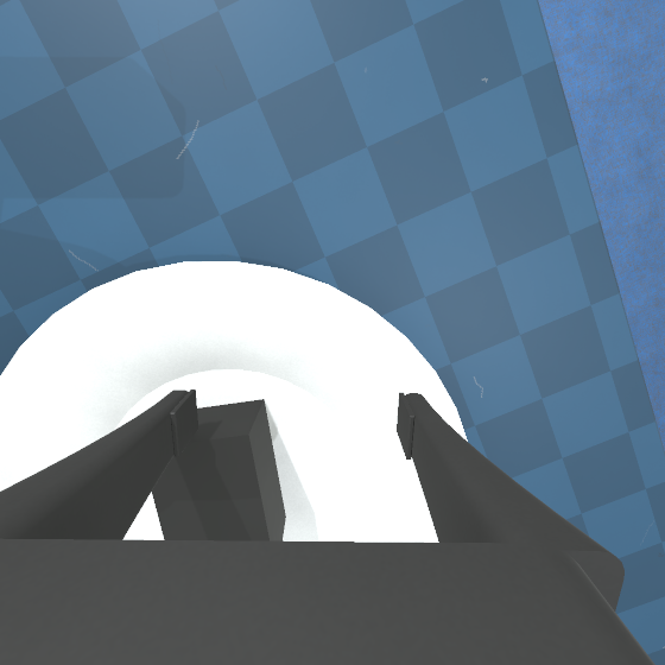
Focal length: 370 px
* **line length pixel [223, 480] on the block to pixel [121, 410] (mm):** 61
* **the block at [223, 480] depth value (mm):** 130
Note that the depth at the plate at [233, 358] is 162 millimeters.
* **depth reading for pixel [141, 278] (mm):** 146
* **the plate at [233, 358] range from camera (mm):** 162
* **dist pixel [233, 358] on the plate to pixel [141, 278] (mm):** 48
